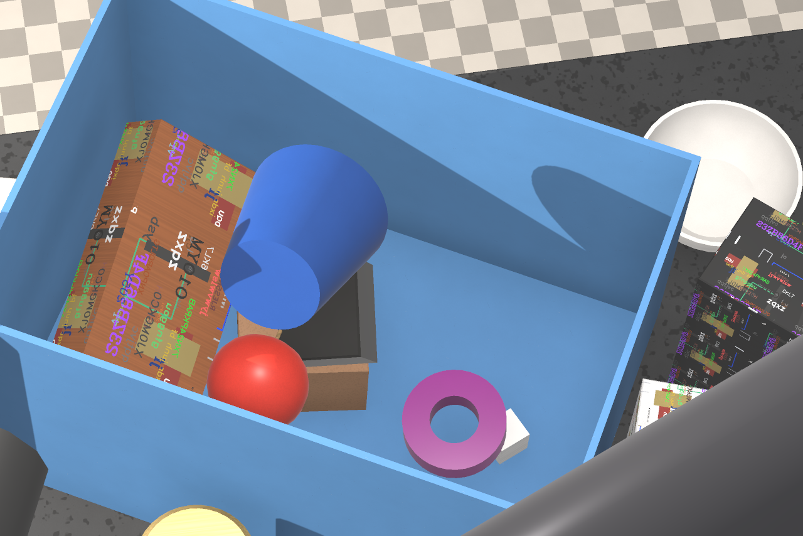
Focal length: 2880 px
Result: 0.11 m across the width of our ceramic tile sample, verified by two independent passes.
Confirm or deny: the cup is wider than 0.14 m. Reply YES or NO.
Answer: NO
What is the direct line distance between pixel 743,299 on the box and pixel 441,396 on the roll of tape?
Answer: about 0.23 m
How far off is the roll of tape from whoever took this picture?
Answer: about 1.86 m
